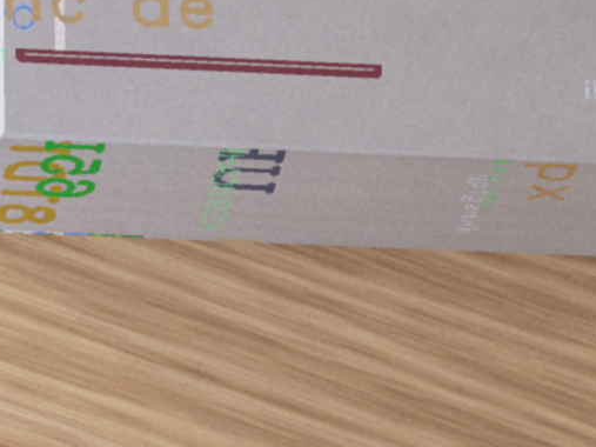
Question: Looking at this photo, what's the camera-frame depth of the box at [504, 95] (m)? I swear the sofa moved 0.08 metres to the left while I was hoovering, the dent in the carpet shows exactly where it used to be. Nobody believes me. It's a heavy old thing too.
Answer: About 0.976 metres

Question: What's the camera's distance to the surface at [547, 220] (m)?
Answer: About 0.994 metres

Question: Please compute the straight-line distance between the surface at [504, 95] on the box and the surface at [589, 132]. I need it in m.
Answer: About 0.017 metres

